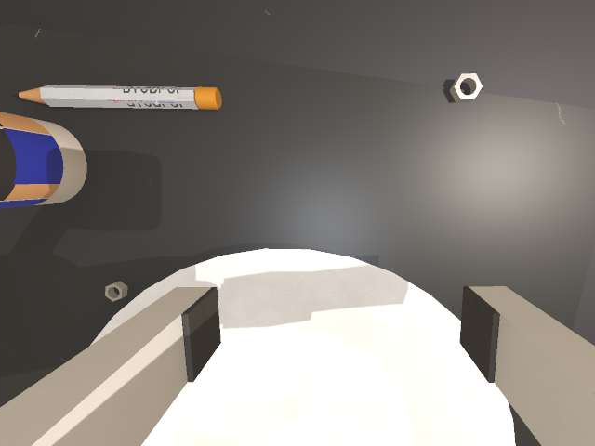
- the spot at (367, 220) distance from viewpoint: 6.7 inches
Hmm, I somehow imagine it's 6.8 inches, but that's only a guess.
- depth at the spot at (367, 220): 6.7 inches
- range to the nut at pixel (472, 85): 5.9 inches
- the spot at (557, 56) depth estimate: 5.8 inches
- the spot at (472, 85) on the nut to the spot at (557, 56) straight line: 2 inches
